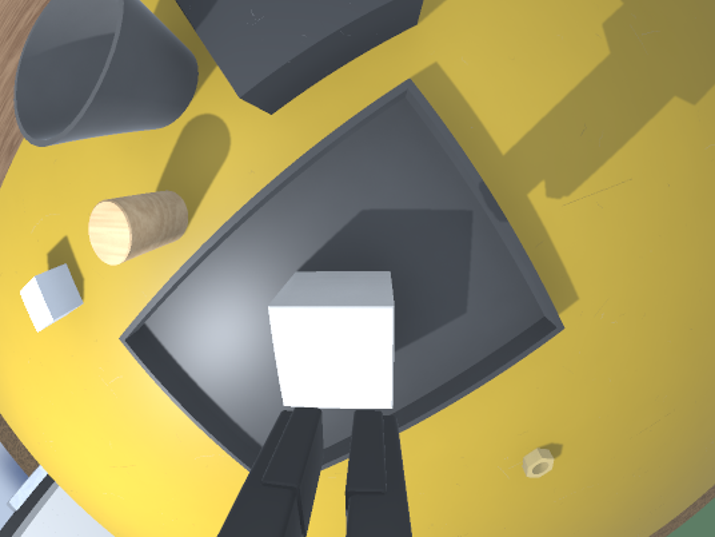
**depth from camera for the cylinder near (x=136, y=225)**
15cm

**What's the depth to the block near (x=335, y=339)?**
15.3cm

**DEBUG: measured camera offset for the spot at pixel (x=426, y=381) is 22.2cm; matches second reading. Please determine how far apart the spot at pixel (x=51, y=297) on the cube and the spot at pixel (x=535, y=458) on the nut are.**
43cm

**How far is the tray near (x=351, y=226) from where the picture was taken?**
19.7cm

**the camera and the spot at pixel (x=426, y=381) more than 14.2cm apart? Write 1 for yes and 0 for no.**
1

